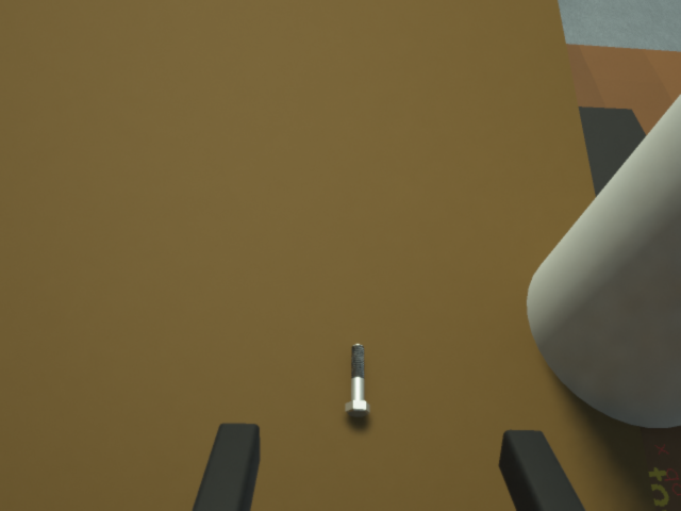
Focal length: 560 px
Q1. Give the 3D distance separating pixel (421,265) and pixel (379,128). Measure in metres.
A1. Approximately 0.07m

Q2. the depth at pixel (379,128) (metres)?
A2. Approximately 0.23m

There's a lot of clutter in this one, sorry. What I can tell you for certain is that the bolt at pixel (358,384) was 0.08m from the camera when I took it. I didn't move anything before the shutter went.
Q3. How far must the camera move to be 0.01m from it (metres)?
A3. 0.07m

